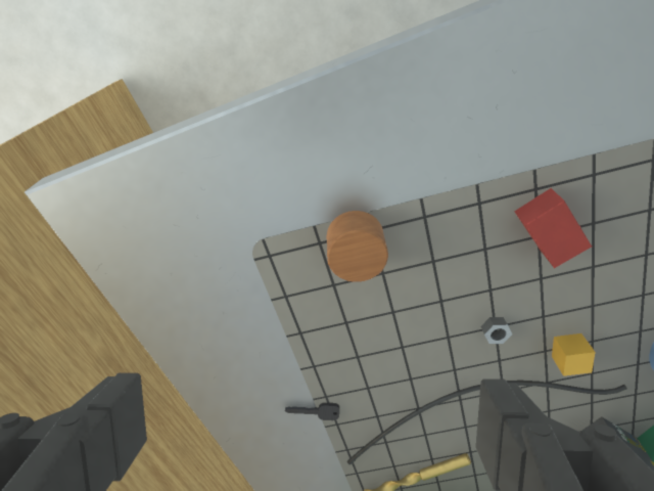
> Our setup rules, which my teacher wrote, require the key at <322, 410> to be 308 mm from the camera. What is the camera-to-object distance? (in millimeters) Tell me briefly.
423 mm, roughly.
